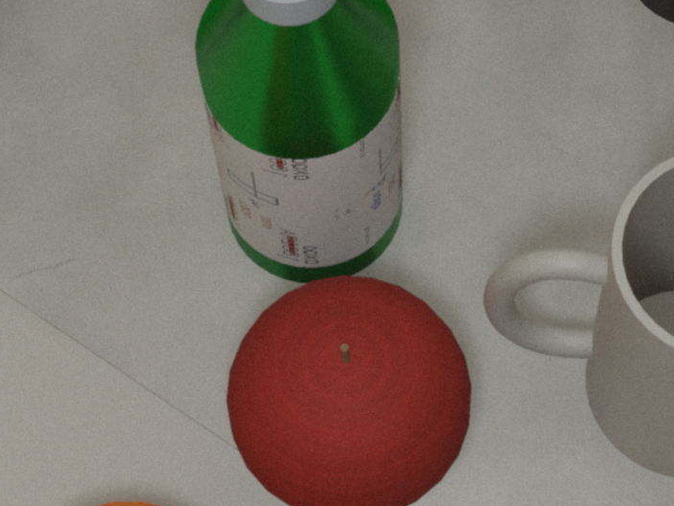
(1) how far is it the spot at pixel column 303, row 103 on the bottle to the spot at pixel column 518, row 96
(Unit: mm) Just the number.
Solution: 160
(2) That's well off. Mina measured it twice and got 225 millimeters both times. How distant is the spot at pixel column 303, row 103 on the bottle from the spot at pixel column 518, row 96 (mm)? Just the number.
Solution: 225
